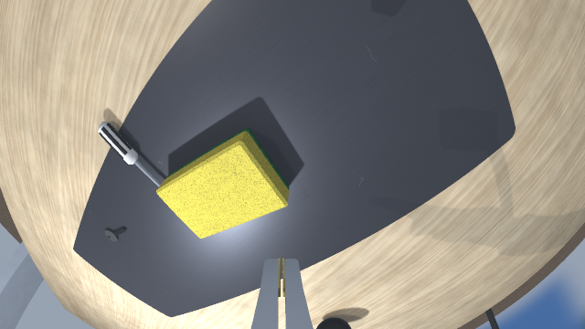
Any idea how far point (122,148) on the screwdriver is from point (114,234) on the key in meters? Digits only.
0.153
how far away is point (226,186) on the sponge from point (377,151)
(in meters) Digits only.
0.113
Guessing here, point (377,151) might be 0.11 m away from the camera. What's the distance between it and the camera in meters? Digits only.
0.176
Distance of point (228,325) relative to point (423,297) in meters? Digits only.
0.336
